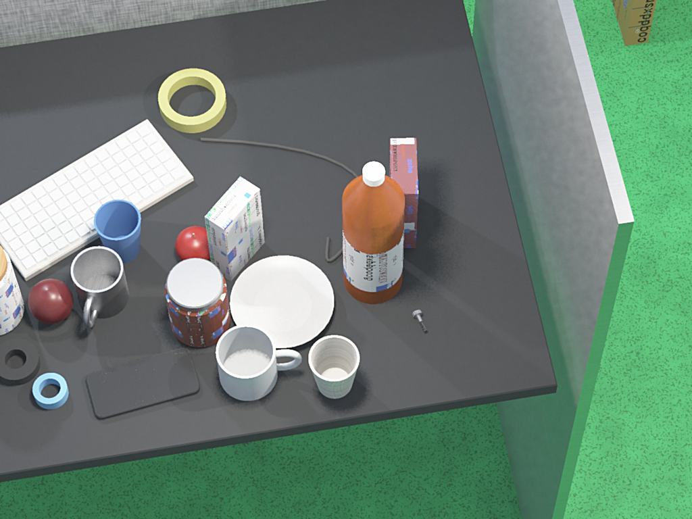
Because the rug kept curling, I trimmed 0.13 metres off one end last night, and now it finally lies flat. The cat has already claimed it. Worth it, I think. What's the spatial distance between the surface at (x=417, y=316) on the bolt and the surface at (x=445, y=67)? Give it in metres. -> 0.45
